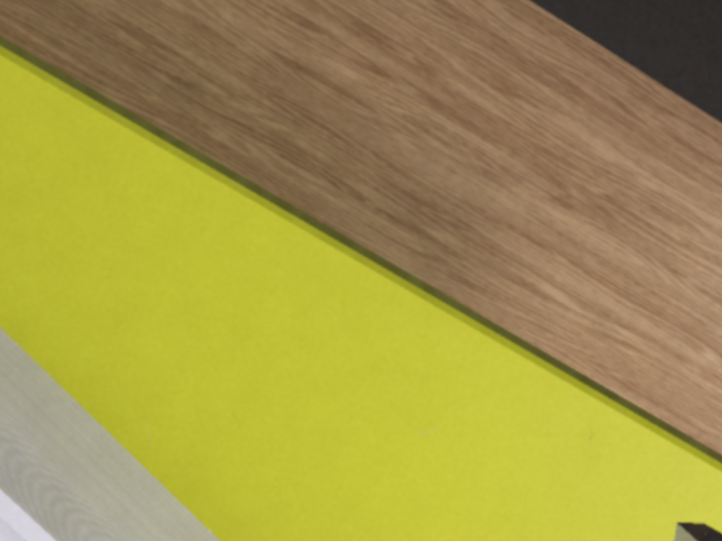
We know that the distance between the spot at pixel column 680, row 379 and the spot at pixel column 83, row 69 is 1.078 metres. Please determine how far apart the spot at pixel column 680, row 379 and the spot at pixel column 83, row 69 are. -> According to the information above, 1.078 metres.
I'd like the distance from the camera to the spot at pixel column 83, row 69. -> 1.06 metres.
